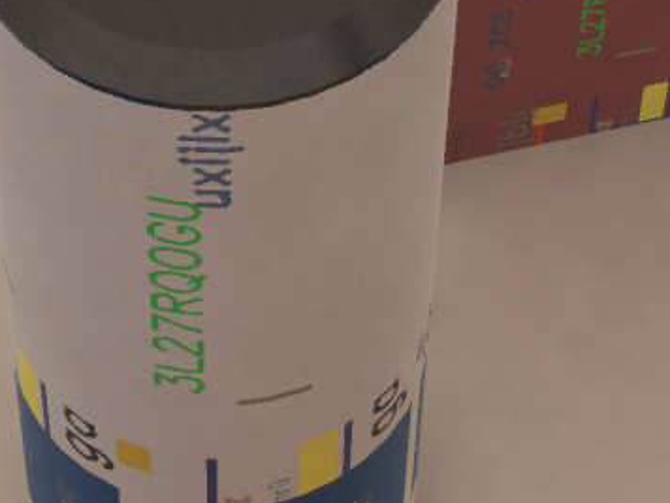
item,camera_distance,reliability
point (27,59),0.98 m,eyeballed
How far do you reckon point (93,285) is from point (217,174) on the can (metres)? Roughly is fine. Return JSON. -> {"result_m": 0.03}
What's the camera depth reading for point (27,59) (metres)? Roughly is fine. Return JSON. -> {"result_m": 0.32}
